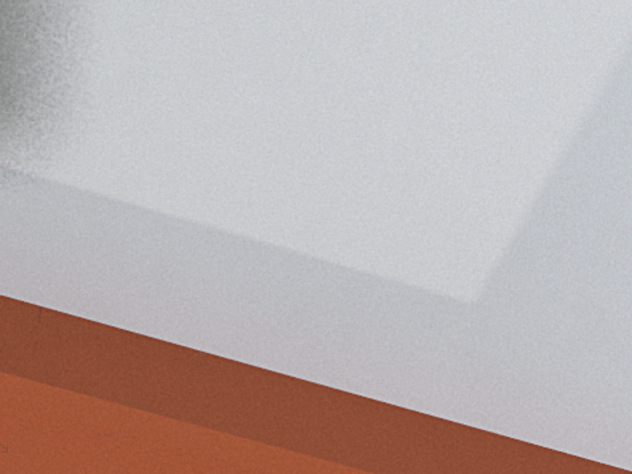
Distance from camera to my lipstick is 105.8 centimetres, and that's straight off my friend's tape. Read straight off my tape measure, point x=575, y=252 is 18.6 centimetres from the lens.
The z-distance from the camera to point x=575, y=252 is 18.6 centimetres.
